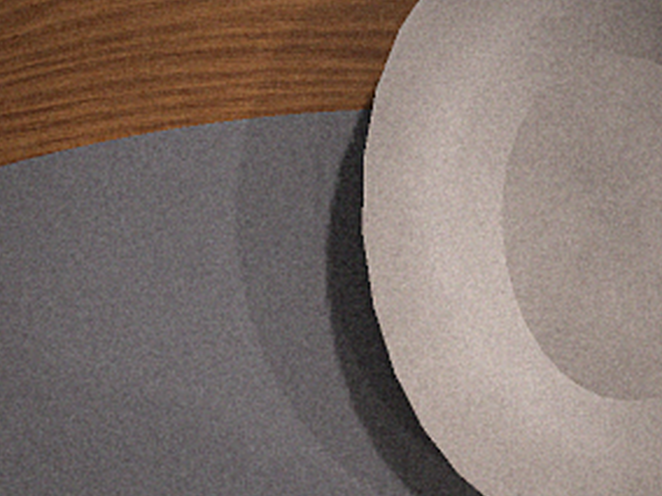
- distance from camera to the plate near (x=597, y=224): 0.166 metres
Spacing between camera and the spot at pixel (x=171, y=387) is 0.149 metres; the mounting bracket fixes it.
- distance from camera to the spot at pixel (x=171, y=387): 0.149 metres
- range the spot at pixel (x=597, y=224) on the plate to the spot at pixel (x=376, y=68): 0.087 metres
